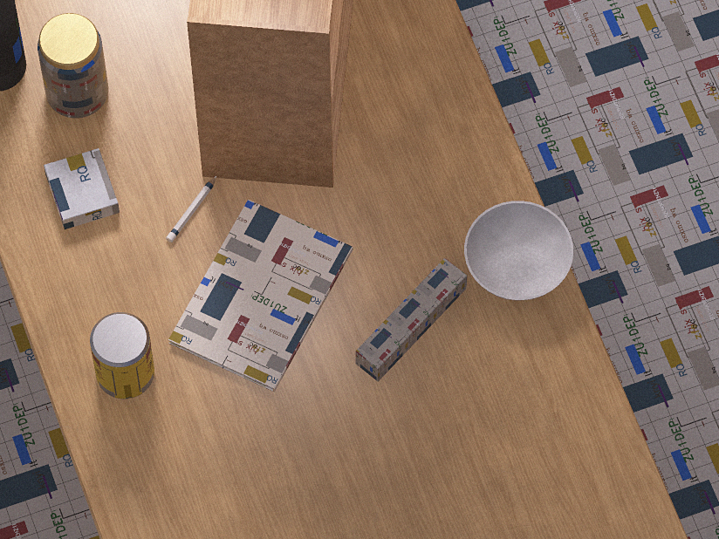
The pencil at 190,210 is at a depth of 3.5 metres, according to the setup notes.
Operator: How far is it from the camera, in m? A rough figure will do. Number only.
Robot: 3.5
